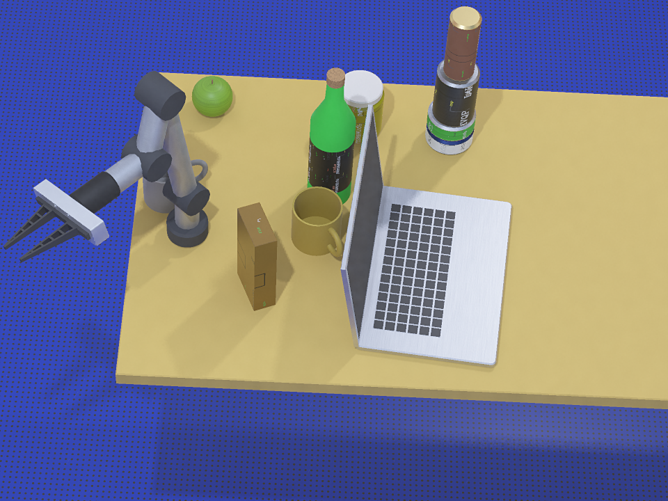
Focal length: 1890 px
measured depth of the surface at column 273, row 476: 381 cm
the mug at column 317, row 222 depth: 324 cm
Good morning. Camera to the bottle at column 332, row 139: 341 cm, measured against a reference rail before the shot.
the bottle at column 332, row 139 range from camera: 341 cm
